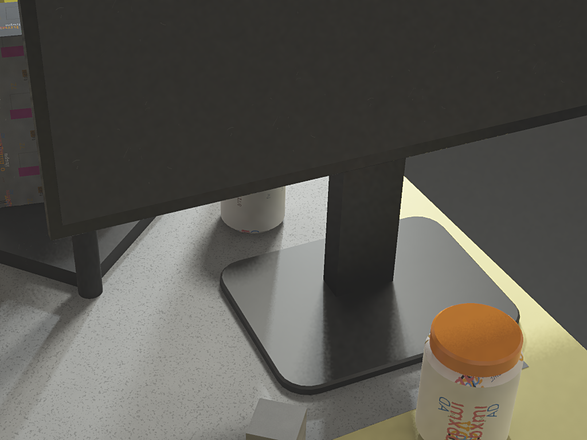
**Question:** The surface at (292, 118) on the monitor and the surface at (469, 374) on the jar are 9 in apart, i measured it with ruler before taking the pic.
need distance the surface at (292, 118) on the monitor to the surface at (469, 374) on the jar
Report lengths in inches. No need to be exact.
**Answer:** 9 in.

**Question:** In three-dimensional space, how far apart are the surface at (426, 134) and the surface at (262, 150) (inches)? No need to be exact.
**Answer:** Around 6 in.

